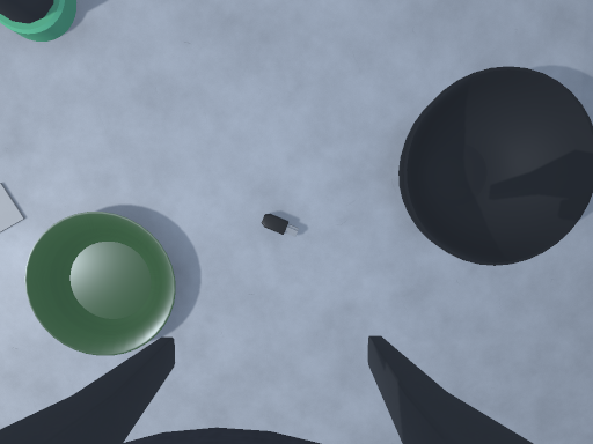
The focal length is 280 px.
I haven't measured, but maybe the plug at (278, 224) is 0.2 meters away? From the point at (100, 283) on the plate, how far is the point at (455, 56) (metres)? 0.533m
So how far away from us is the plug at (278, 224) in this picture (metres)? 0.352m
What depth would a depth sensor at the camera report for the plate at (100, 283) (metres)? 0.365m
